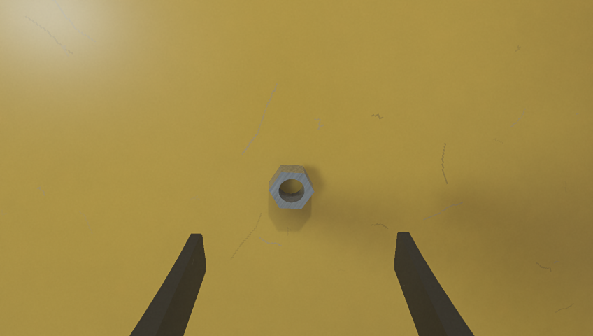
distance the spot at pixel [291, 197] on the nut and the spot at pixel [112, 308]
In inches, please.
4.9 in
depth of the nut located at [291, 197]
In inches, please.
7.4 in
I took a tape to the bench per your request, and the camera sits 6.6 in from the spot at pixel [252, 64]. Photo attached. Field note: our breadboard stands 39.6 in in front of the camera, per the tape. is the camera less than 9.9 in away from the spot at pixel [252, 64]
yes
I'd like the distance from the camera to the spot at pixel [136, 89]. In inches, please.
6.7 in
